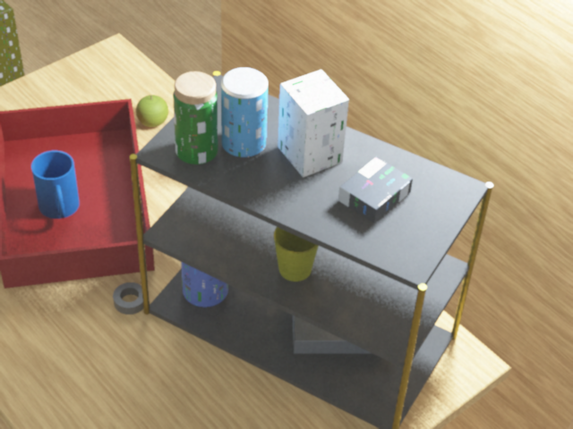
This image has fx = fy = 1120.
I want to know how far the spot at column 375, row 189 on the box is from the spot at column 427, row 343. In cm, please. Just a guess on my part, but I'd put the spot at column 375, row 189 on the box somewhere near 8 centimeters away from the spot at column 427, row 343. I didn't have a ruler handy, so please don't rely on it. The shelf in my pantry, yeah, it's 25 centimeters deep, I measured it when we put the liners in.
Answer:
40 centimeters
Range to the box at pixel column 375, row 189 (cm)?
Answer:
158 centimeters
